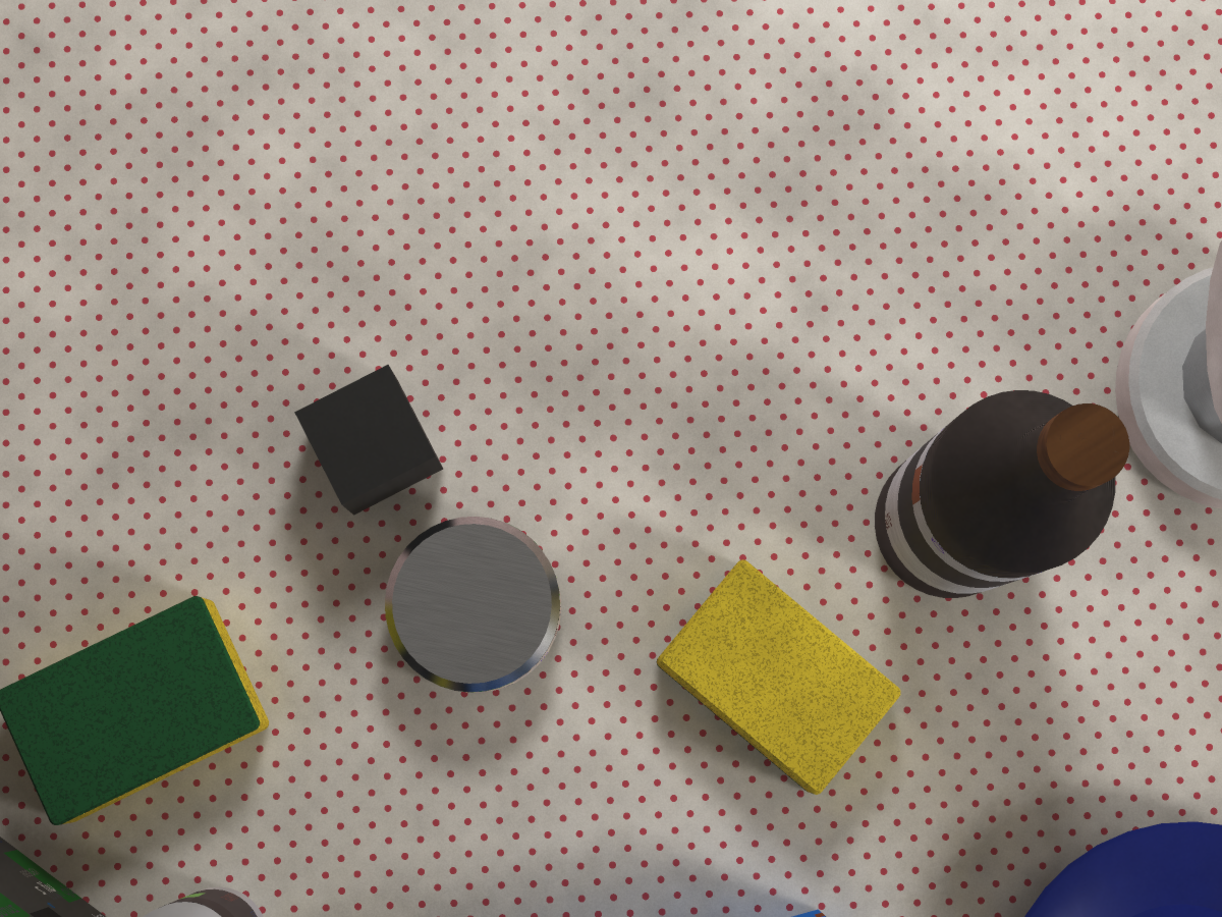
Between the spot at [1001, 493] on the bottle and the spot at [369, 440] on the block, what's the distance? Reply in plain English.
Approximately 325 millimetres.
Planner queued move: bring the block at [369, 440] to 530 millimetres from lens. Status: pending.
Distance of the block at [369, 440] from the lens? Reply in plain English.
It's roughly 1007 millimetres from the lens.
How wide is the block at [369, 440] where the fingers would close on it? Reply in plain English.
My estimate is 51 millimetres.
